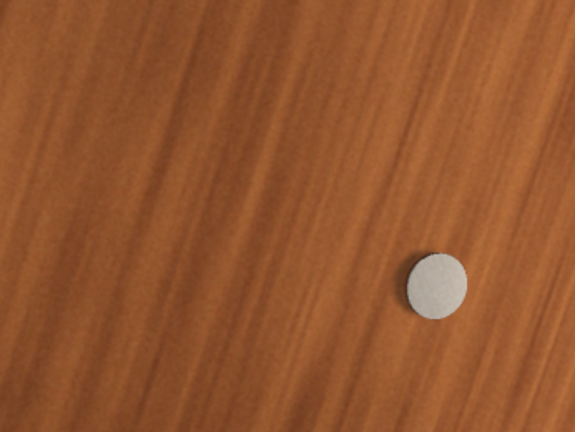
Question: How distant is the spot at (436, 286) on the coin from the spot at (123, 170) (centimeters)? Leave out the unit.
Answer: 10.1

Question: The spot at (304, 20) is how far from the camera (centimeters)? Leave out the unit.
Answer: 15.9

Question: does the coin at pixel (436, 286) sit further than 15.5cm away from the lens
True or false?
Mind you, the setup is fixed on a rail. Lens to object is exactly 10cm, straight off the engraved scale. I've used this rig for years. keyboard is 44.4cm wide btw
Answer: False

